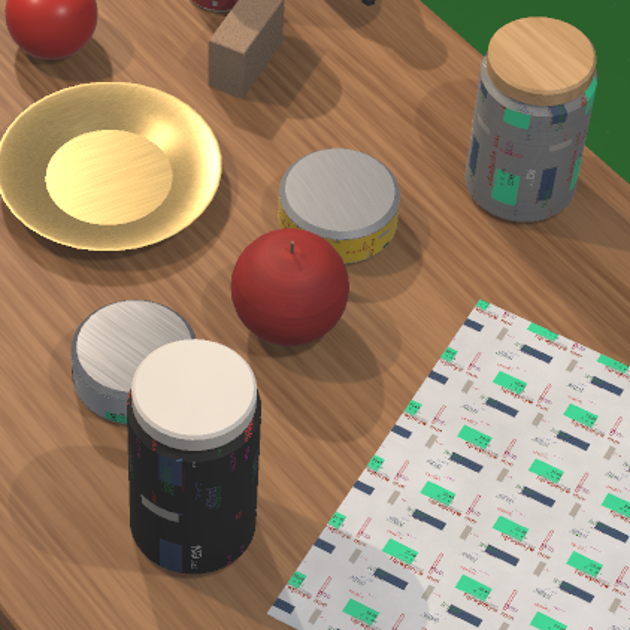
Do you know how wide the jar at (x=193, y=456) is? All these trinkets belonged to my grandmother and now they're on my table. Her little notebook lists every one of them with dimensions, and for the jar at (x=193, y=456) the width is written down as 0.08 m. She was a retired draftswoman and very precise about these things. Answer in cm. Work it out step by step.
True size ~ 8.0 cm (given)
So the width is 8.0 cm.
